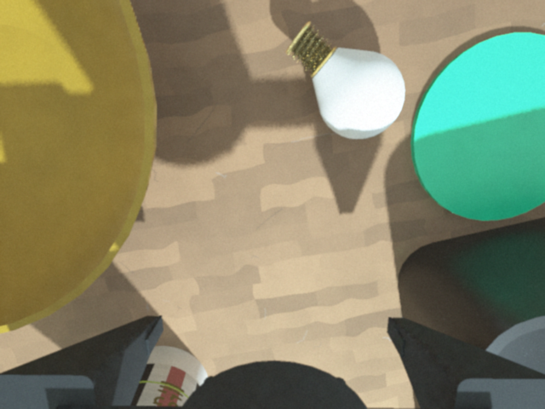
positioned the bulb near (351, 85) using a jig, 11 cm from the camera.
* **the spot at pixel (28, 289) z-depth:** 11.6 cm
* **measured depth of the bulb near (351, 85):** 11 cm
